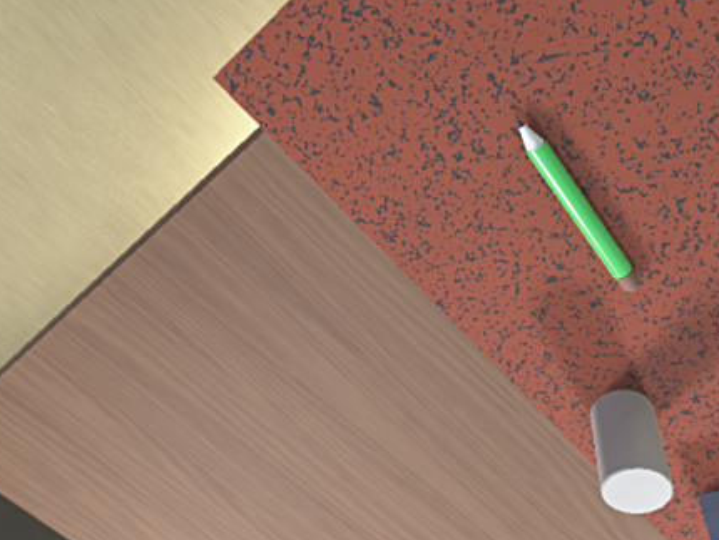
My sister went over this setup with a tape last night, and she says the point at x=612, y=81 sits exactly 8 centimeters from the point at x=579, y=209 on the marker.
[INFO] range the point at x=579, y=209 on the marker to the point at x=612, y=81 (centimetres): 8
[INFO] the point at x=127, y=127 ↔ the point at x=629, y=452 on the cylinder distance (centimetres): 123
